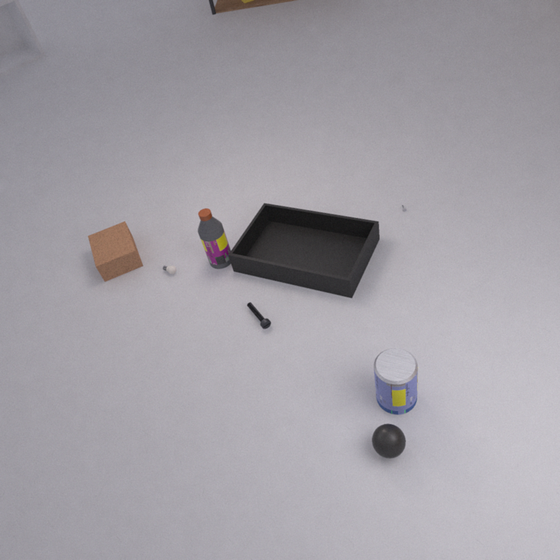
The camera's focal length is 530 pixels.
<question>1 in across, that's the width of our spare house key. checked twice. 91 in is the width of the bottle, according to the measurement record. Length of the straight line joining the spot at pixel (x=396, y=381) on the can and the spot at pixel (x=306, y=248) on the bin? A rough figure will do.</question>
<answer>20 in</answer>
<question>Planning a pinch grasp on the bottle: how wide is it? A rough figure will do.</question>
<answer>About 2 in, going by the photo. Is 91 in a typo?</answer>
